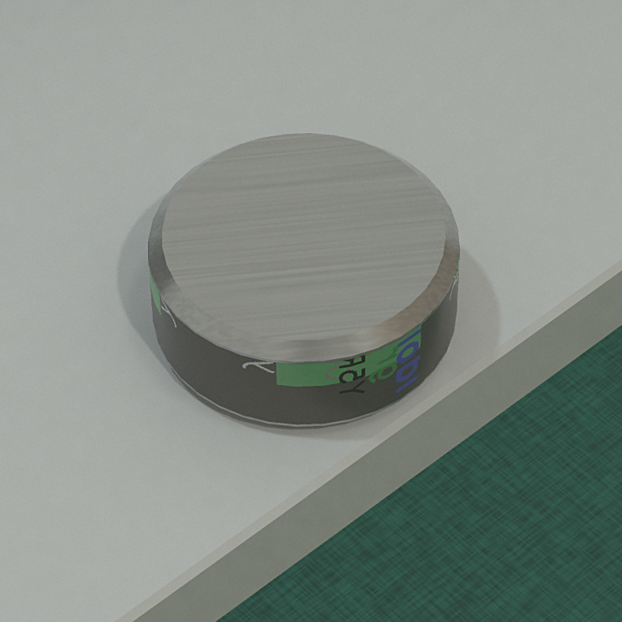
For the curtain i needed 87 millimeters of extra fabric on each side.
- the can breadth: 83 millimeters.
